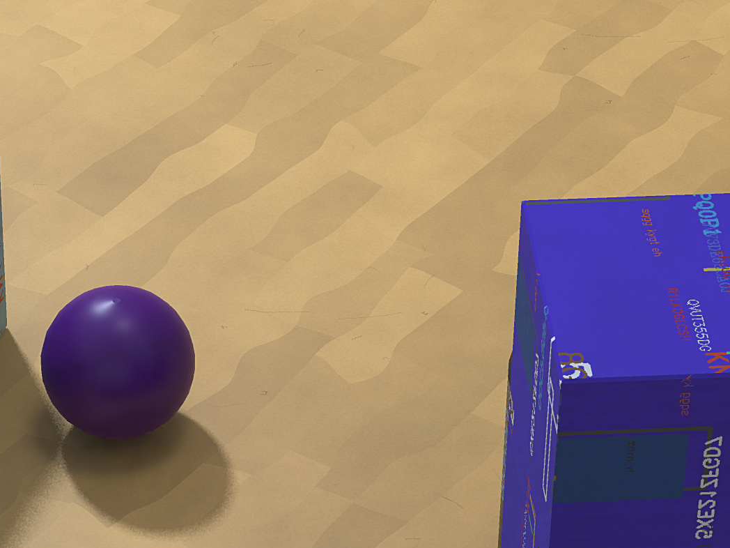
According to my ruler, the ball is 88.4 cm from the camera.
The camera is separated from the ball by 88.4 cm.
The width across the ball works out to 3.8 cm.
